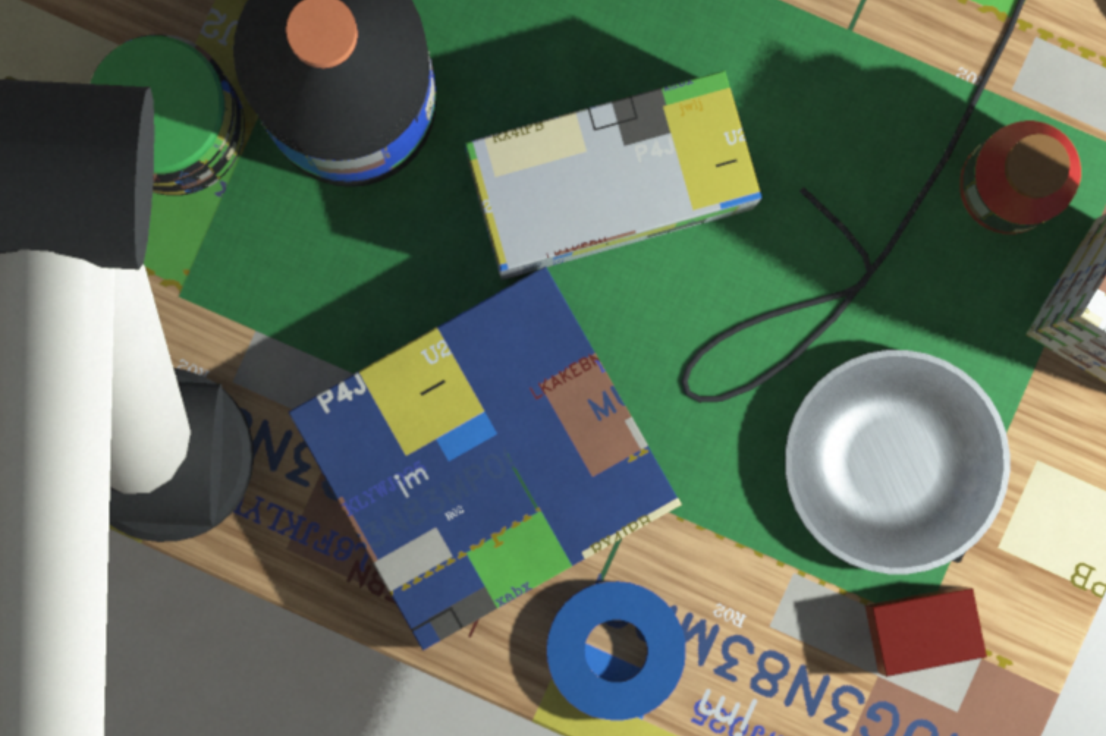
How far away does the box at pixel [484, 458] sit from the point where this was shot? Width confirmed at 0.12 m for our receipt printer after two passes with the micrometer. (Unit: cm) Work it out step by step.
Actual size ≈ 14.7 cm
Edge pixels: (355, 531), (612, 385)
Size in pixels = √((612 − 355)² + (531 − 385)²) = 296 px
Focal length ≈ 4020 px
Distance = focal length × actual size / size in pixels = 4020 × 14.7 / 296 = 199.6 cm
